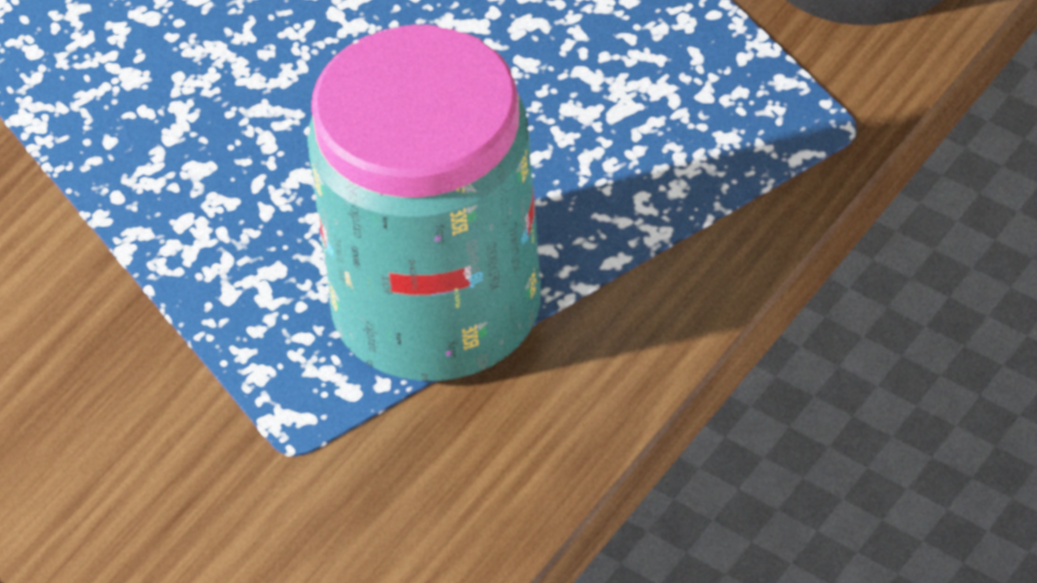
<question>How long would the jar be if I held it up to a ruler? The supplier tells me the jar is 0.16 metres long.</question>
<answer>0.16 metres</answer>
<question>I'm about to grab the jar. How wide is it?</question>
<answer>approx. 0.09 metres</answer>
